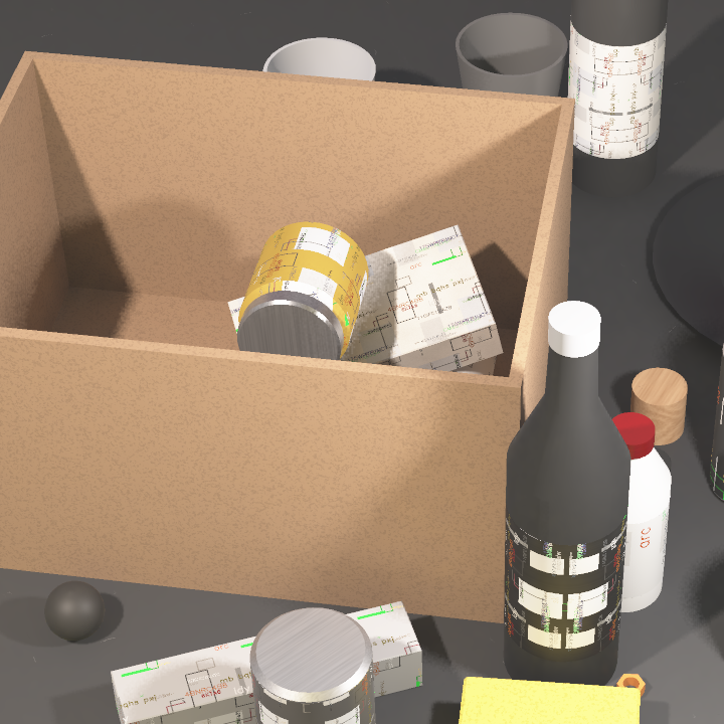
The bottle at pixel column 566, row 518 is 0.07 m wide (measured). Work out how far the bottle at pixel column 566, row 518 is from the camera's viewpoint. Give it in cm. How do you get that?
True size = 7.0 cm (as stated)
Edges: (506, 488), (627, 495)
Apparent size = √((627 - 506)² + (495 - 488)²) = 121 px
Focal length ≈ 2240 px
Distance from the camera = focal length · true size / apparent size = 2240 · 7.0 / 121 = 129.6 cm
